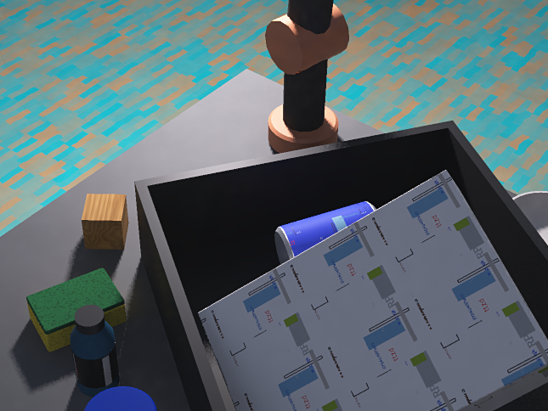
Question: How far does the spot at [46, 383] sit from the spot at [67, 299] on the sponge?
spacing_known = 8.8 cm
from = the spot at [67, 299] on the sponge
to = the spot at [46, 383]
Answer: 8.8 cm

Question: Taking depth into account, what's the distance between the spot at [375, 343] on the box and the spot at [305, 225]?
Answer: 17.7 cm

